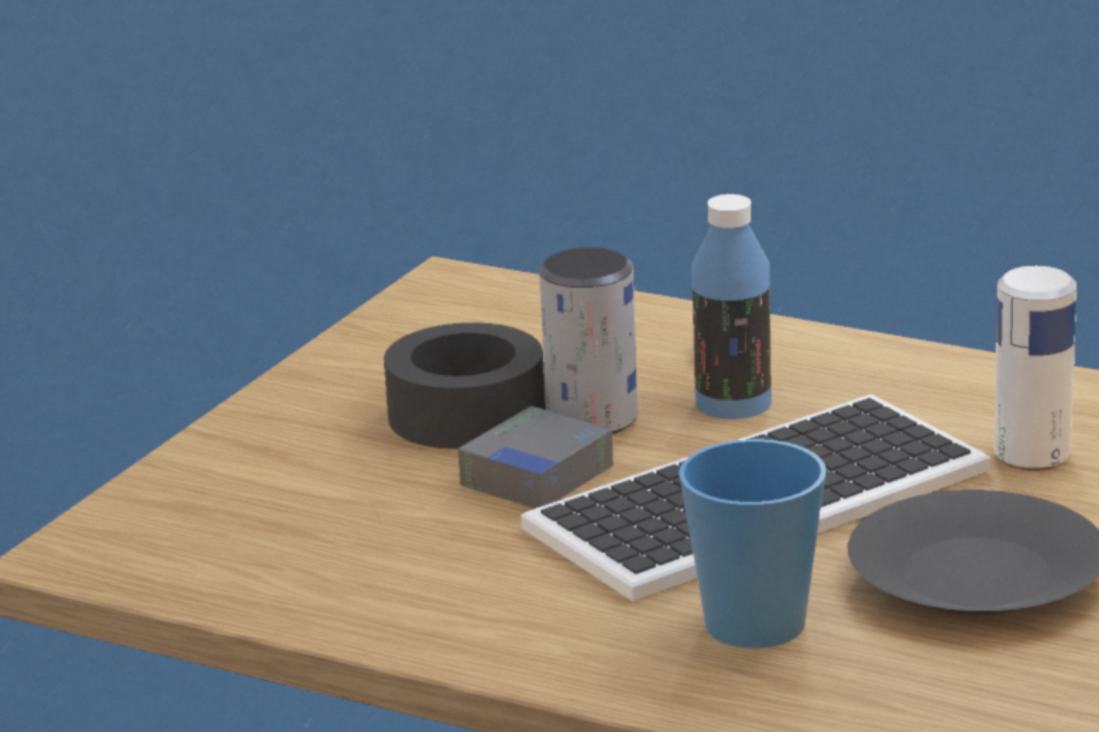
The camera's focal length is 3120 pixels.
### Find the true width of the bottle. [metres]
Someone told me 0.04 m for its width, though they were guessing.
0.05m

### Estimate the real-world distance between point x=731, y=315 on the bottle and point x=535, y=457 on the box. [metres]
0.19m

